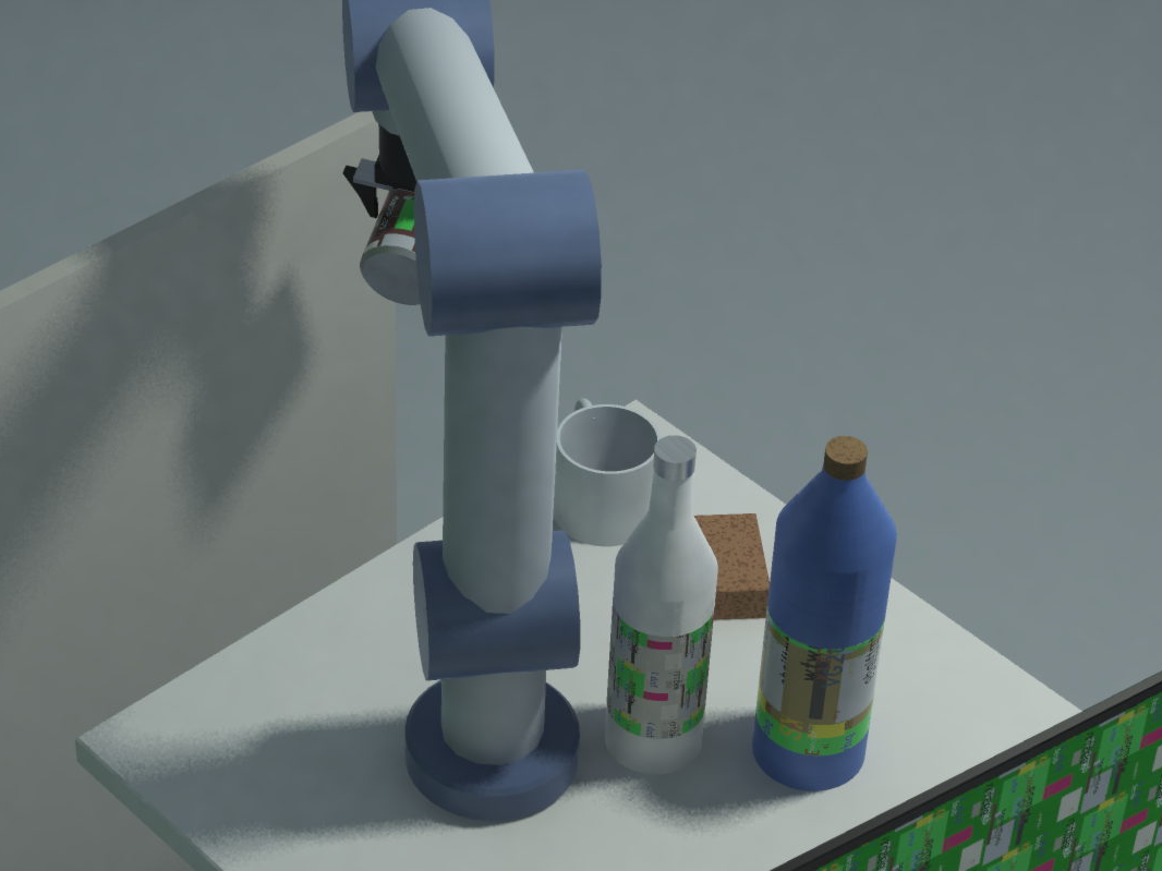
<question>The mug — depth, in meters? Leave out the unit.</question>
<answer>2.43</answer>
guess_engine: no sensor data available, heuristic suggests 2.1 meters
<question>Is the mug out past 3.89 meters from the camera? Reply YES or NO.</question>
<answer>NO</answer>
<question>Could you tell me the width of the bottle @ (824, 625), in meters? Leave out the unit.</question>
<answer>0.09</answer>
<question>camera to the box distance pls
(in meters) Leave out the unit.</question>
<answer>2.42</answer>
